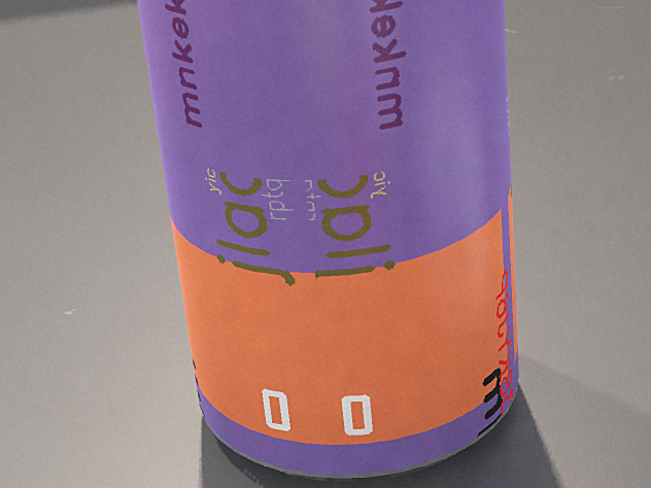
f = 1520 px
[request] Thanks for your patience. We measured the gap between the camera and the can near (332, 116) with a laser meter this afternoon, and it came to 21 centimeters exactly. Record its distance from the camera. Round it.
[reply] 21 centimeters
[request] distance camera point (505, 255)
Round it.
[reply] 24 centimeters
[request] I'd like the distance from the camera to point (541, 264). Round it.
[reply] 30 centimeters
